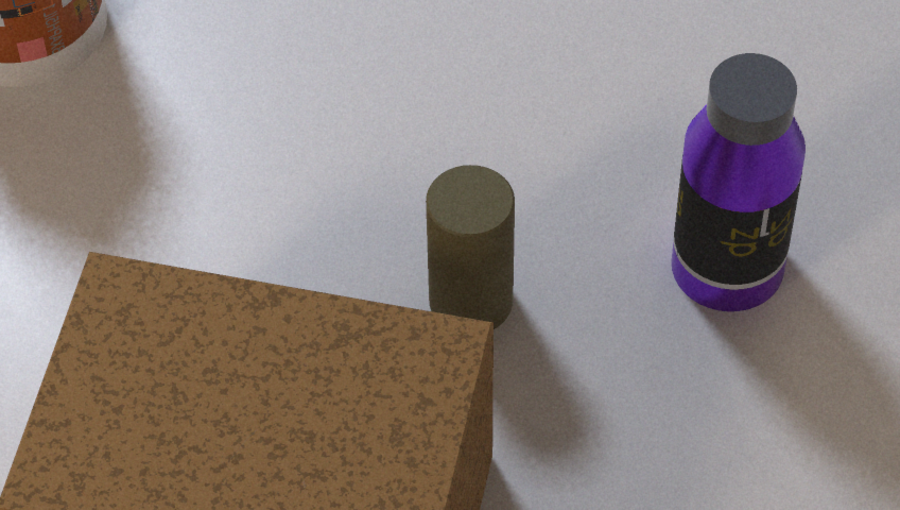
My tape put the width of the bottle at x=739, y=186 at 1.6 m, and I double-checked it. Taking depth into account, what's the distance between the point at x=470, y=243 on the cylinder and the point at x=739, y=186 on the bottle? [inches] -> approximately 3.8 inches
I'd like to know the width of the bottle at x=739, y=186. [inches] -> About 1.6 inches, going by the photo. Is 1.6 m a typo?
